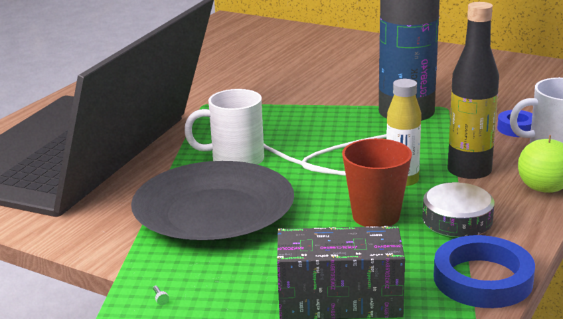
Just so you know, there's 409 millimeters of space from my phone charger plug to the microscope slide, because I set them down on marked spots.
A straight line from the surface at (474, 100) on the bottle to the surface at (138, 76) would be 439 millimeters long.
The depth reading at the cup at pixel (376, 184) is 1060 millimeters.
